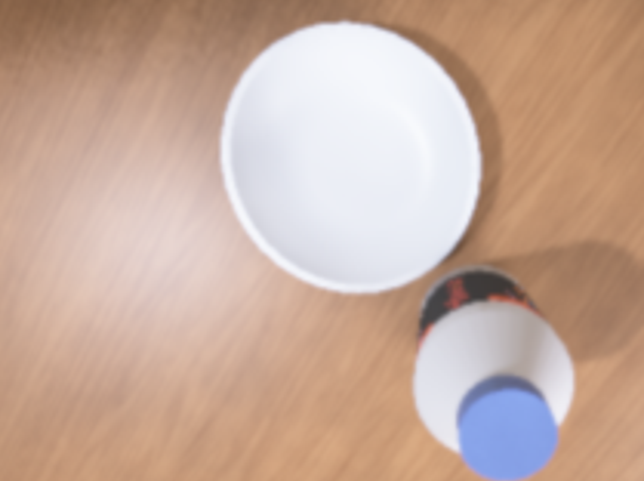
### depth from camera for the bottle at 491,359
0.172 m

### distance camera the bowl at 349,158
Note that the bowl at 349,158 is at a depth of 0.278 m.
0.278 m

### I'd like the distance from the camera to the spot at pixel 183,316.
0.307 m

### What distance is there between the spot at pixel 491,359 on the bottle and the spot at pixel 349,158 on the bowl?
0.133 m

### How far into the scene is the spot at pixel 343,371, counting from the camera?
0.296 m

